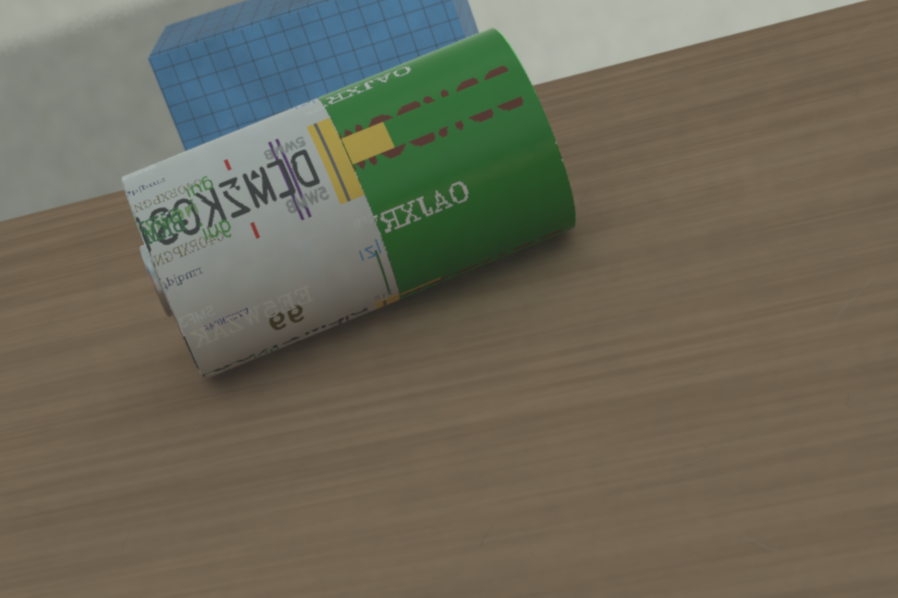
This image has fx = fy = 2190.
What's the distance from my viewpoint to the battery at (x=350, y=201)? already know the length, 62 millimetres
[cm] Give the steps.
Real span = 6.2 cm (as stated)
Edges: (152, 282), (549, 122)
Span in pixels = sqrt((549 - 152)^2 + (282 - 122)^2) = 428 px
Distance = focal length * real span / span in pixels = 2190 * 6.2 / 428 = 31.7 cm
